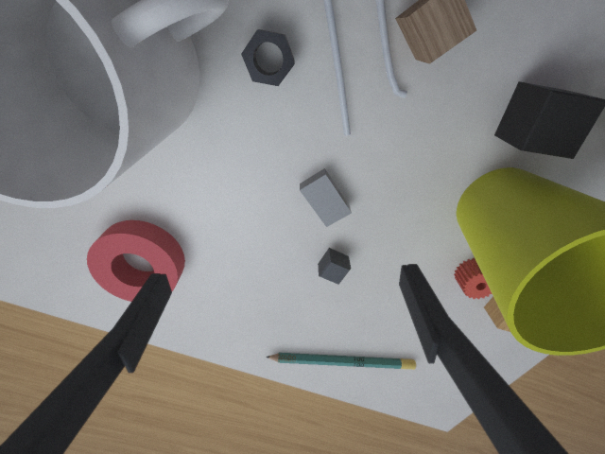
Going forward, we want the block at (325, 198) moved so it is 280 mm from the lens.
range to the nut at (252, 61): 183 mm
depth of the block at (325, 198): 229 mm
